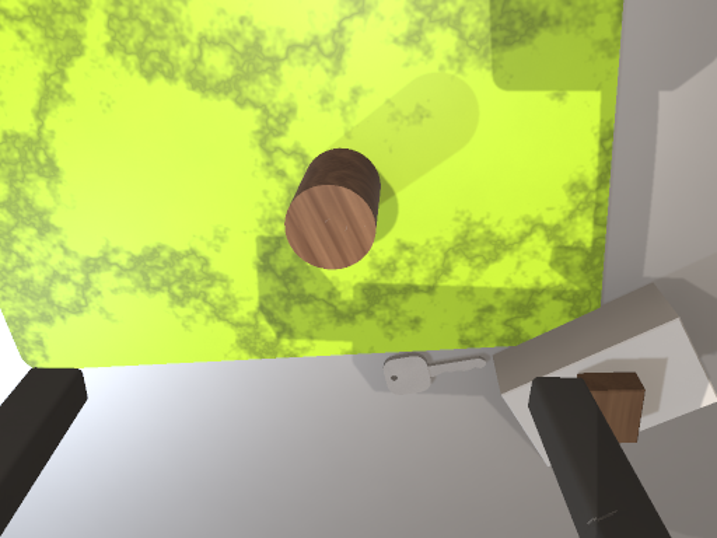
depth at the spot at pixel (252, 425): 0.39 m
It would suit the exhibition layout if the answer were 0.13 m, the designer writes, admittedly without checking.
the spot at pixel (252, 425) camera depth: 0.39 m
